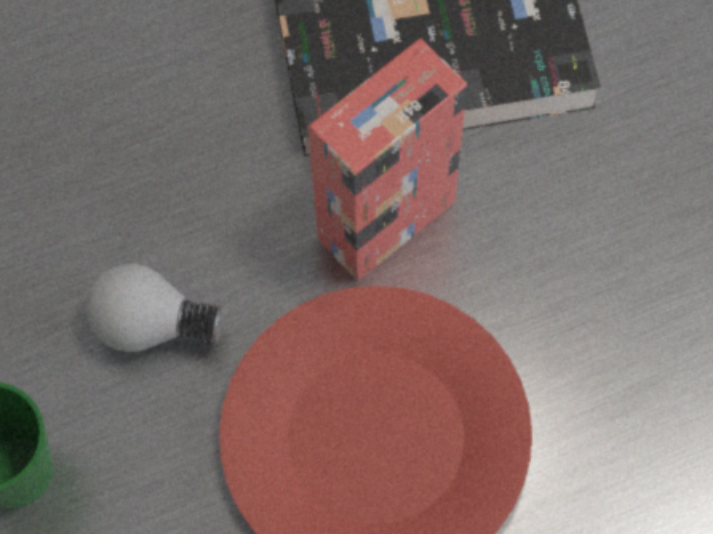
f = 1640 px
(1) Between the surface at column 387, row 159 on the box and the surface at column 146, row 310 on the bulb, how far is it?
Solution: 19.1 centimetres.
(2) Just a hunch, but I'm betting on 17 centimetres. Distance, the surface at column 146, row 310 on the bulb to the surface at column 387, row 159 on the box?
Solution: 19.1 centimetres.
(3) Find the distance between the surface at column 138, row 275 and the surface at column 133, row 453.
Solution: 11.5 centimetres.
